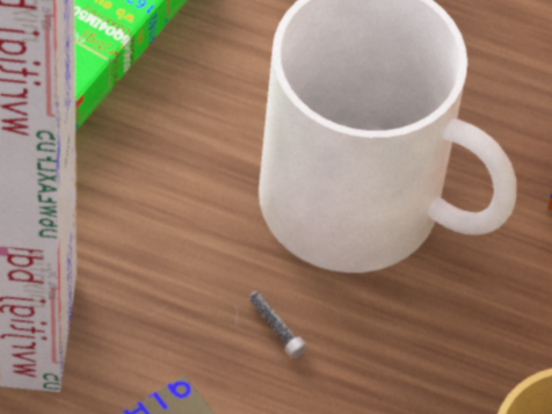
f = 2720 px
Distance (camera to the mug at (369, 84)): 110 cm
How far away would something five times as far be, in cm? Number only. 550
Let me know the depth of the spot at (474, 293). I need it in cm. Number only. 108.7
